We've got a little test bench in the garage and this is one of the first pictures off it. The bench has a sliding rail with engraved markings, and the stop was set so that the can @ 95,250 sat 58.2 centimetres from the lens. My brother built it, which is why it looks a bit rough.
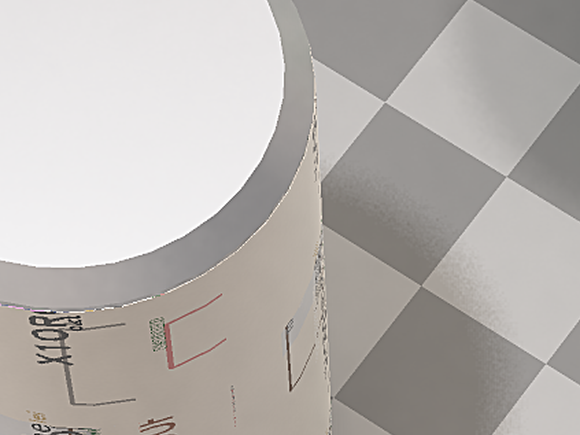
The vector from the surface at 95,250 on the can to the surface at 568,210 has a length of 15.8 centimetres.
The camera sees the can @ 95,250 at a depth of 58.2 centimetres.
